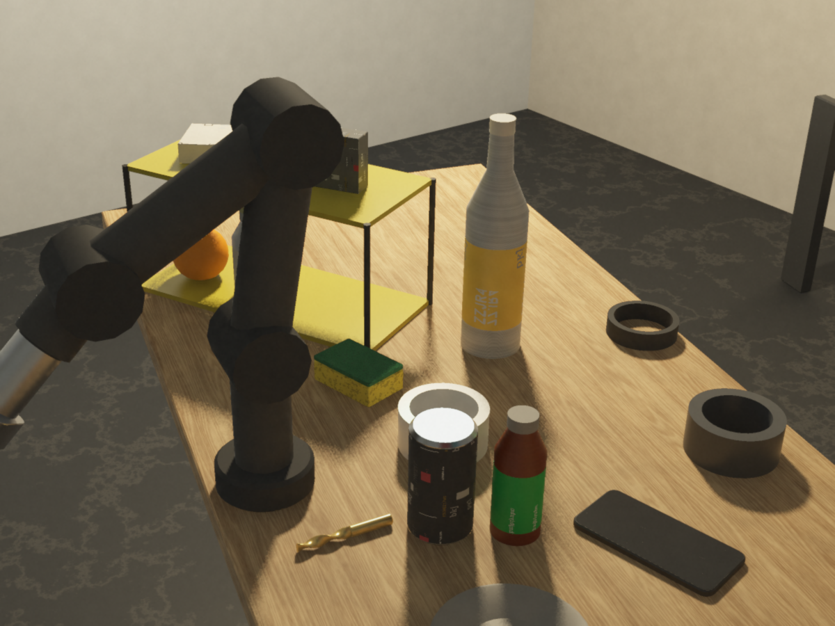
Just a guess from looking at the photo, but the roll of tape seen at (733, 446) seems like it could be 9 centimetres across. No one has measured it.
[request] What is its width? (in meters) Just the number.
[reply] 0.102
